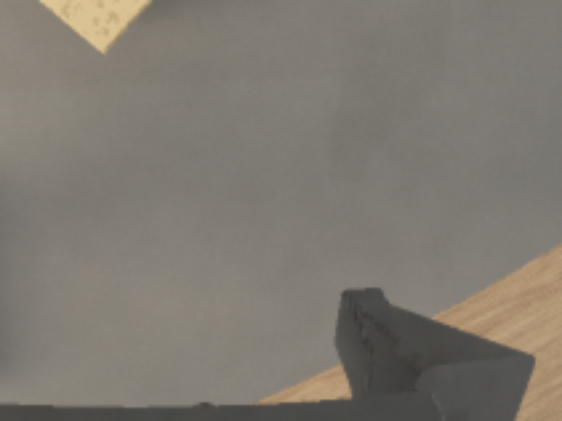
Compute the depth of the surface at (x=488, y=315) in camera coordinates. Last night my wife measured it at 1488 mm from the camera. 1488 mm.
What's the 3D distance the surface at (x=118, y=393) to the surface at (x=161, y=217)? 61 mm.
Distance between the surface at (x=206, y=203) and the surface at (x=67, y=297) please 46 mm.
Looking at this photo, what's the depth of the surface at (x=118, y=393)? 194 mm.
